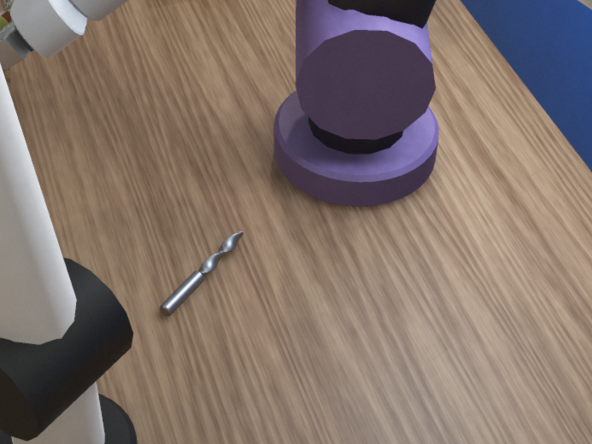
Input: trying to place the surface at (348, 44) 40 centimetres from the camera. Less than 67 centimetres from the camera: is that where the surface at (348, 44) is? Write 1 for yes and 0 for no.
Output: 0
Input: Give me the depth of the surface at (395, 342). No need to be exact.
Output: 86 centimetres.
